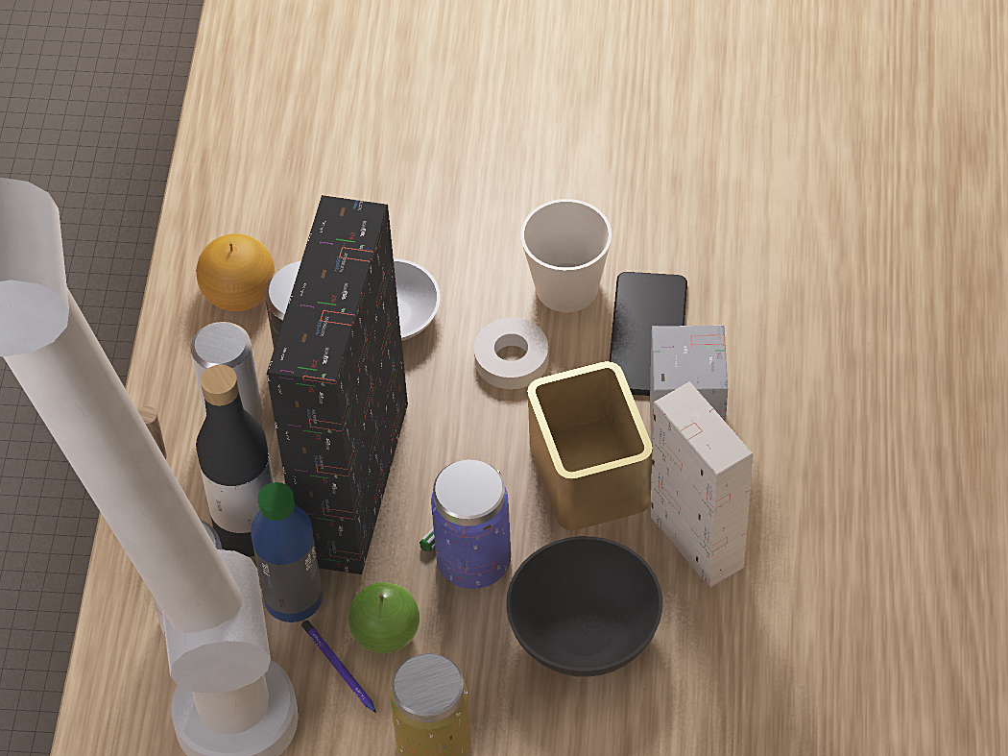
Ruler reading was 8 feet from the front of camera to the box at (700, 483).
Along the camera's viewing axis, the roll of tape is 9 feet out.
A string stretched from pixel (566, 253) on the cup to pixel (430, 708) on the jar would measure 2 feet.
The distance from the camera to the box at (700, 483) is 8 feet.
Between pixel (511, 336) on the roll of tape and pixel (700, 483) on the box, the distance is 1 foot.
